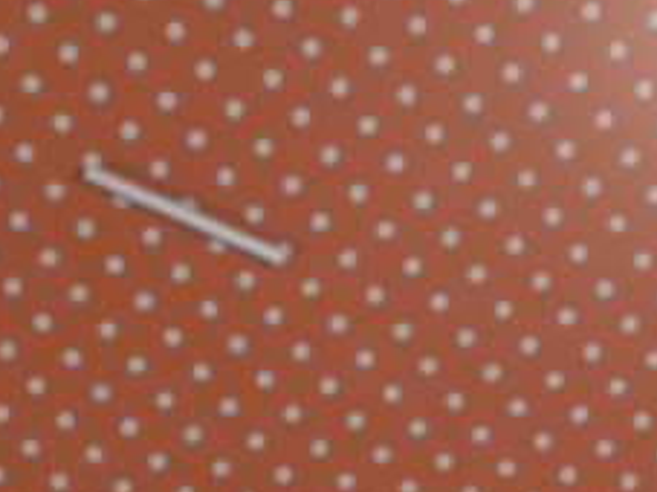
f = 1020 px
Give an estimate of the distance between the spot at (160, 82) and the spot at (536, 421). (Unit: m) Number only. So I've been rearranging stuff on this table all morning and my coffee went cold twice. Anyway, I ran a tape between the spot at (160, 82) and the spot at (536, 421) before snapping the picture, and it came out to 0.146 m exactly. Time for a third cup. 0.146
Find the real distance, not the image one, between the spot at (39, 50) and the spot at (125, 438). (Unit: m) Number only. 0.111
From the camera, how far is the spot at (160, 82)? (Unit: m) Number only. 0.279
